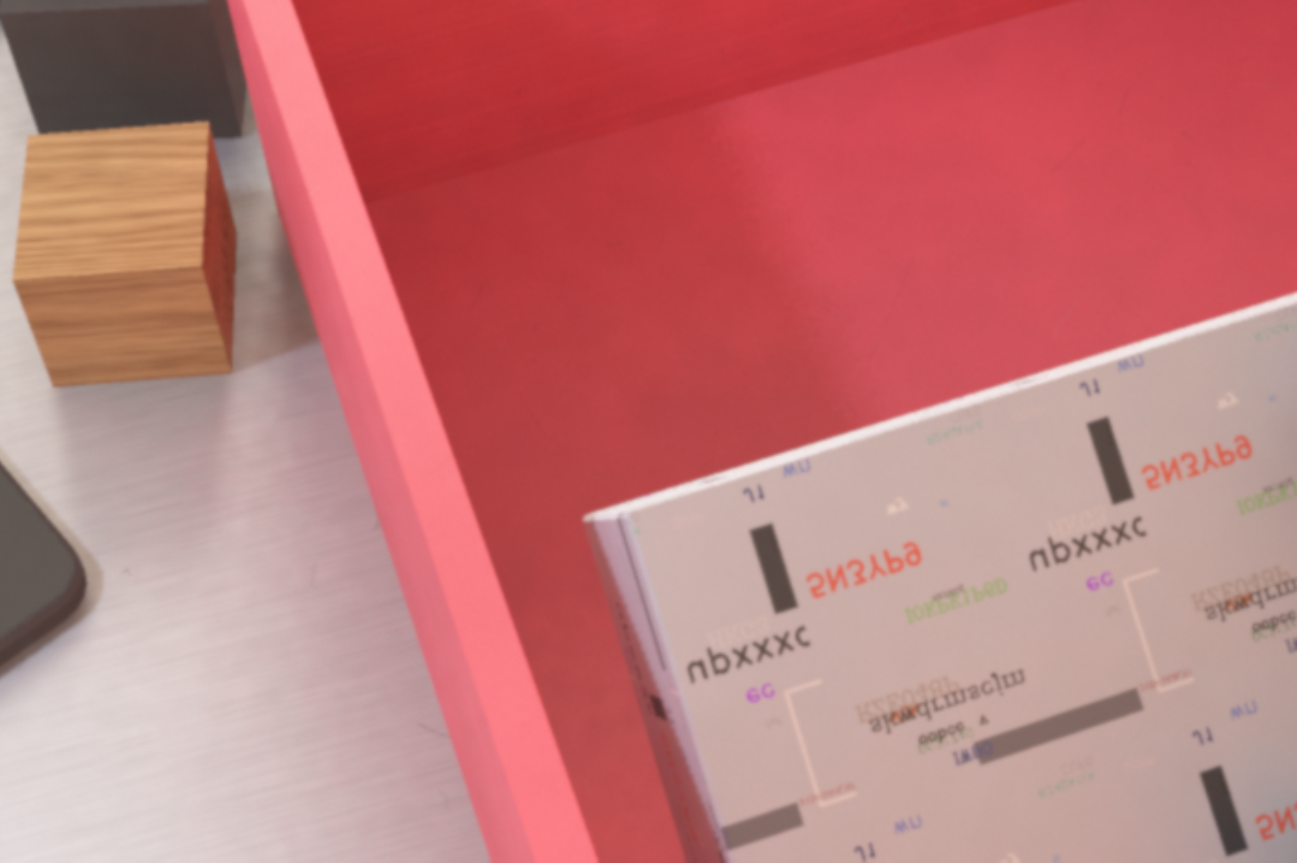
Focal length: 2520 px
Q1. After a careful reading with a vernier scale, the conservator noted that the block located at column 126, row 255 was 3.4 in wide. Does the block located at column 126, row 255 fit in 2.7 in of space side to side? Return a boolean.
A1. false

